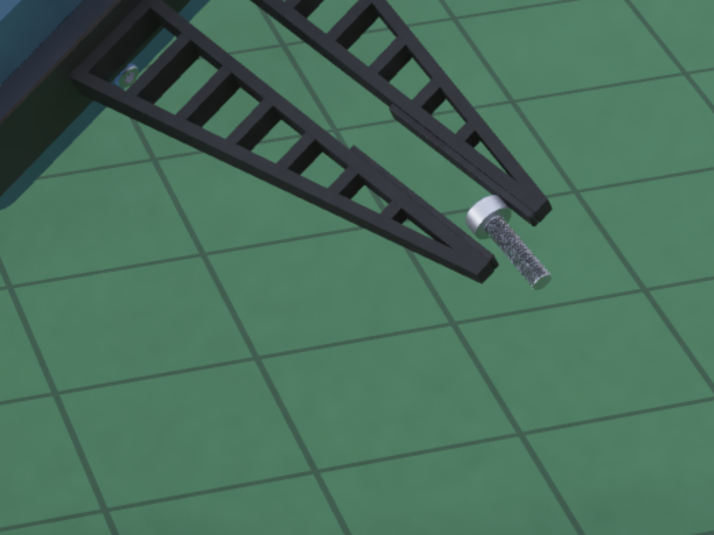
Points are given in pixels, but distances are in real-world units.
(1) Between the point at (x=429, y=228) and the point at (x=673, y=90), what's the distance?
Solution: Around 395 mm.
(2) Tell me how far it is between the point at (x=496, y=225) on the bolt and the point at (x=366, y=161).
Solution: The distance is about 28 mm.
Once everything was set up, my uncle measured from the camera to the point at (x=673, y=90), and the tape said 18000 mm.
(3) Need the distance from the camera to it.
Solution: 18000 mm can't be right. It looks like about 1035 mm.
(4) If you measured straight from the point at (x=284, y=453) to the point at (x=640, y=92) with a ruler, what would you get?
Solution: I get 200 mm.
